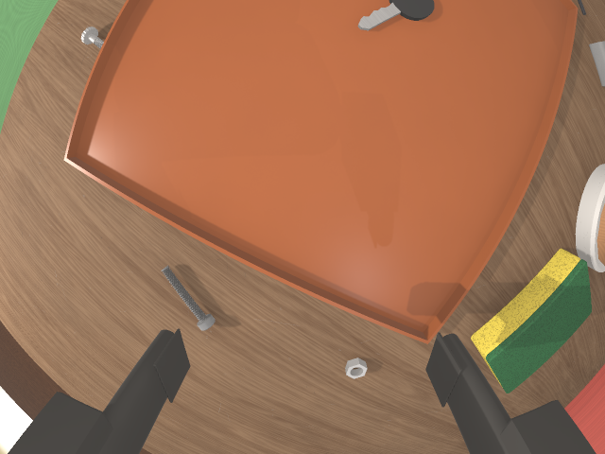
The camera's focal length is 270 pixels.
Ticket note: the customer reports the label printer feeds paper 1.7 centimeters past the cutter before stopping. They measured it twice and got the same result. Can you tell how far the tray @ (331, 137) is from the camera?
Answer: 12.7 centimeters.
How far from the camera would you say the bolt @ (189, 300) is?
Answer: 14.9 centimeters.
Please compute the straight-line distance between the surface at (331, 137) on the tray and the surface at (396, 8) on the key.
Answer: 8 centimeters.
